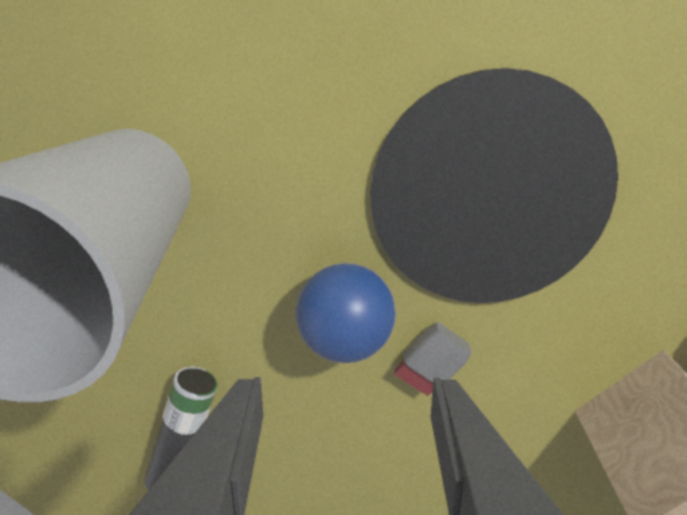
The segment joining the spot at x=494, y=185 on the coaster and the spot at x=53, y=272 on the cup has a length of 6.9 inches.
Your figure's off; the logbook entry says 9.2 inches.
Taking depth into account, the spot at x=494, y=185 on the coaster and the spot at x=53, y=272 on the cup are 9.2 inches apart.
